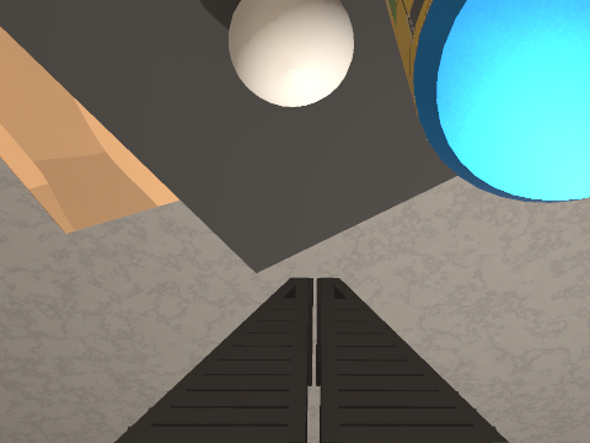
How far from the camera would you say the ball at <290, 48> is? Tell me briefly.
About 18.8 centimeters.
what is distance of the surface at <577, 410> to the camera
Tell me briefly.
192.6 centimeters.
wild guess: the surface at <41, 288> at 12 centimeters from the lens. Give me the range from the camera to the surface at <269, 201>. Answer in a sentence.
The camera is 28.1 centimeters from the surface at <269, 201>.
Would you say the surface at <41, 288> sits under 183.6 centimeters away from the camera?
yep
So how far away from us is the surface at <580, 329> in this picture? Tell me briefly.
Depth: 165.1 centimeters.
